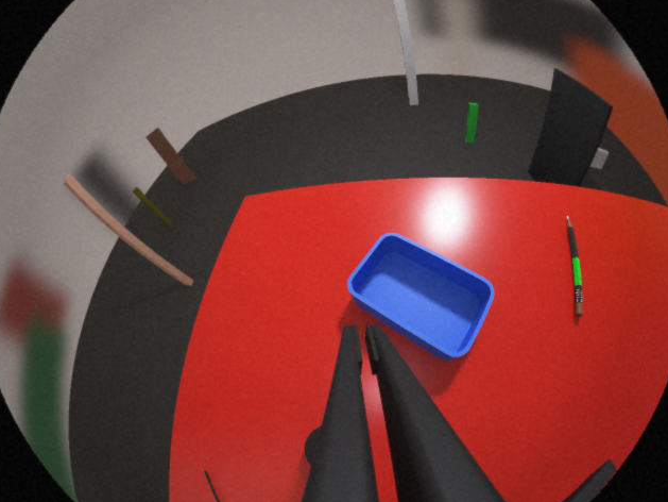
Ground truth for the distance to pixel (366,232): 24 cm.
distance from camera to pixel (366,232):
24 cm
